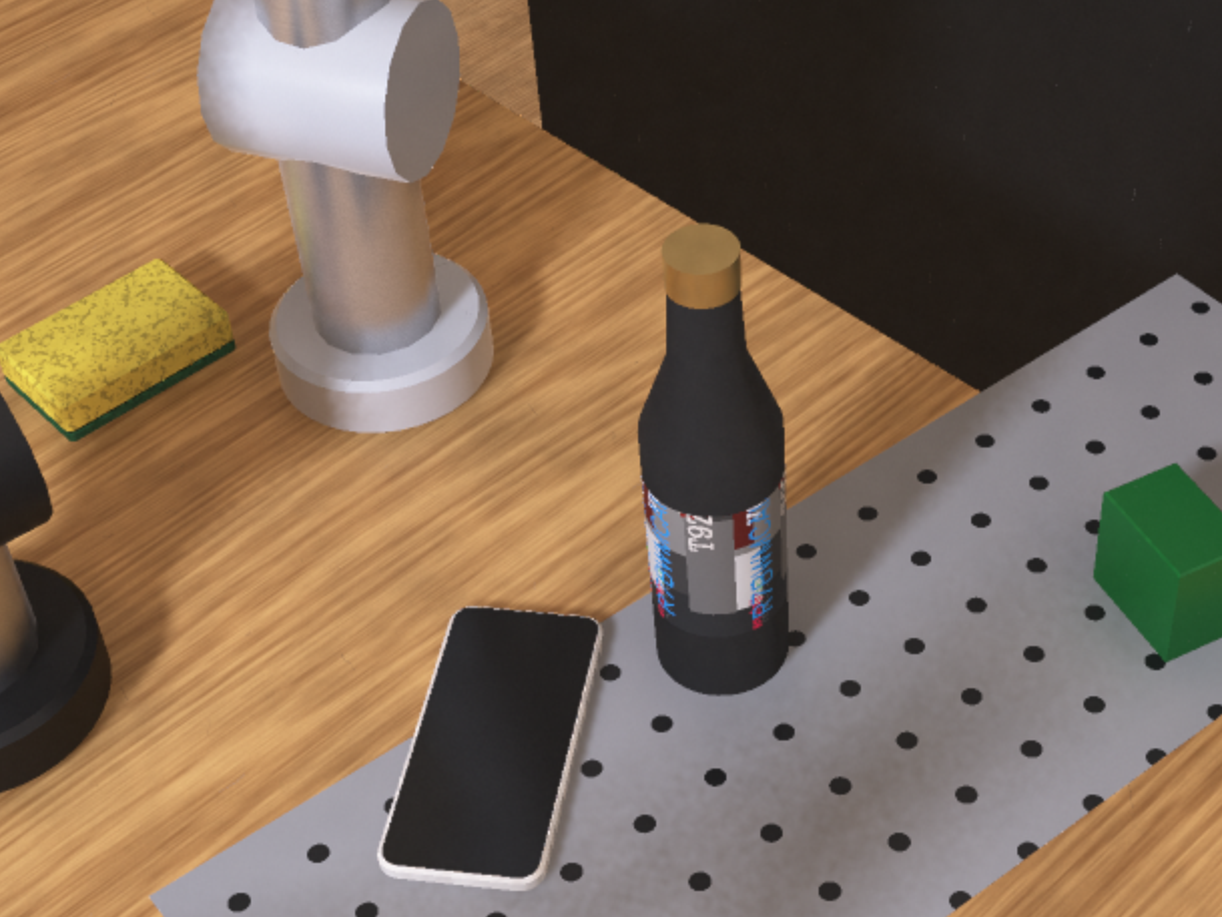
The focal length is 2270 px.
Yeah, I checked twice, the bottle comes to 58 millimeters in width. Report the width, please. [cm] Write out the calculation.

True size ~ 5.8 cm (from the question)
Answer: 5.8 cm
